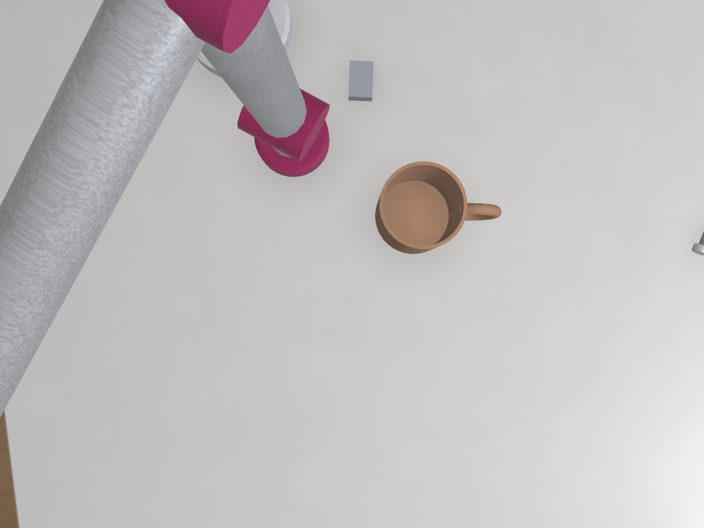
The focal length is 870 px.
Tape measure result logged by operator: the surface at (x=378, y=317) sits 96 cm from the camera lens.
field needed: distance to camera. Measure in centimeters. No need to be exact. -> 96 cm
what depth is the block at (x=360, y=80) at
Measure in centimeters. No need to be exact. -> 95 cm
